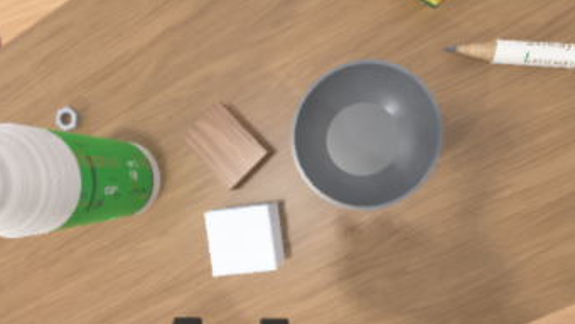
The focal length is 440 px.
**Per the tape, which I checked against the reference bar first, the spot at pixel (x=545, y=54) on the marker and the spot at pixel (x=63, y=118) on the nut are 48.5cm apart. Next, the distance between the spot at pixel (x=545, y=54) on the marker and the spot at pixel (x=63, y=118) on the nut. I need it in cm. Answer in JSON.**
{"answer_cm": 48.5}

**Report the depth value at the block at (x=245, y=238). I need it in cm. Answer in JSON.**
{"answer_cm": 40.6}

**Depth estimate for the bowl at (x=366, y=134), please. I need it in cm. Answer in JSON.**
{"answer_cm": 45.2}

